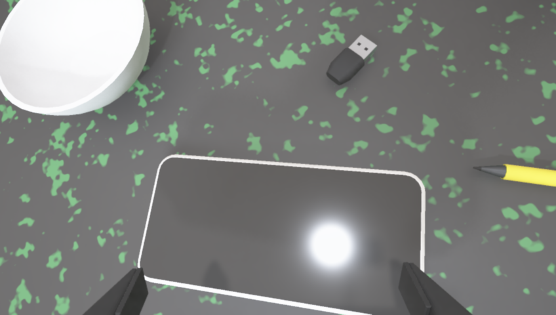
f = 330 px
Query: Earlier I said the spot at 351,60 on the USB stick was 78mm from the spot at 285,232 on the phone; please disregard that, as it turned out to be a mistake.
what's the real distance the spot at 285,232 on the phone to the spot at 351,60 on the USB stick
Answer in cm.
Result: The spot at 285,232 on the phone and the spot at 351,60 on the USB stick are 10.2 centimetres apart.
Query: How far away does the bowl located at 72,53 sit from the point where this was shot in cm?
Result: The bowl located at 72,53 sits 23.4 centimetres from the camera.
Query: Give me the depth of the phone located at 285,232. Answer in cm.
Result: Seen from the camera, the phone located at 285,232 lies at a depth of 17 centimetres.
